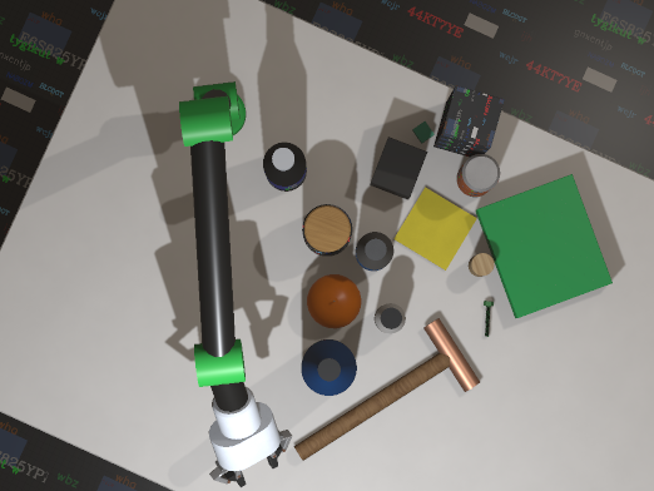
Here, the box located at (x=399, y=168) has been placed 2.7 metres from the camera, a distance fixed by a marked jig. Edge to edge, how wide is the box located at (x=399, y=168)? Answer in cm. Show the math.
Distance from the camera = 270.0 cm (your figure)
Edges: (378, 160), (417, 175)
Span in the image = sqrt((417 - 378)**2 + (175 - 160)**2) = 42 px
Focal length ~ 2200 px
Actual span = distance from the camera * span in the image / focal length = 270.0 * 42 / 2200 = 5.2 cm
